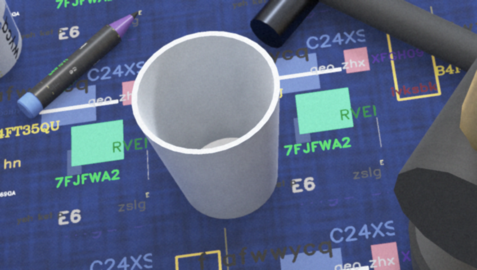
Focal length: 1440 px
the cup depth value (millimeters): 915
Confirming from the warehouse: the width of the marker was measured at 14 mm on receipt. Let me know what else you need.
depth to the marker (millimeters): 898
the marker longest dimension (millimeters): 99
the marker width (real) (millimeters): 14
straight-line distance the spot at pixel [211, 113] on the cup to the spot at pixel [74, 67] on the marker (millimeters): 105
